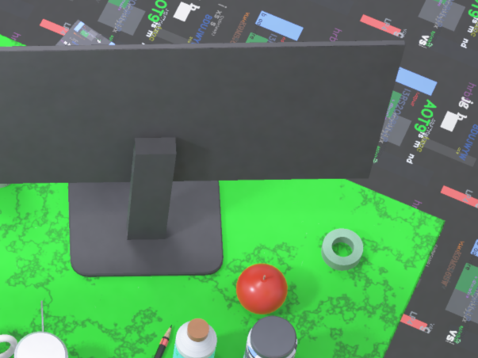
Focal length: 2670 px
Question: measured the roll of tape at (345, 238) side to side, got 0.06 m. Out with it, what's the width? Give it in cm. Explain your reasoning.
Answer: Physical size ≈ 6.0 cm (given)
No estimate is needed, so the answer is 6.0 cm.
